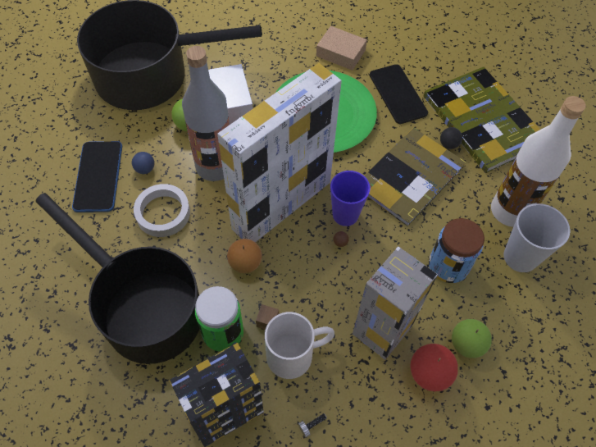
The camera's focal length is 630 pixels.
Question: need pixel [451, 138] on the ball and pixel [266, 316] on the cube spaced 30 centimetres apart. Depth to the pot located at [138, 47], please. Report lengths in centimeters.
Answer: Around 137 centimetres

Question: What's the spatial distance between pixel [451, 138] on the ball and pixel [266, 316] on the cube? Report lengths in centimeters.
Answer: Around 51 centimetres

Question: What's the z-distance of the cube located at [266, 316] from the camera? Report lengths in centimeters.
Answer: Around 104 centimetres

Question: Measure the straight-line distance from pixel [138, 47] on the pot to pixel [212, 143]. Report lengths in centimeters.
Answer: Around 42 centimetres

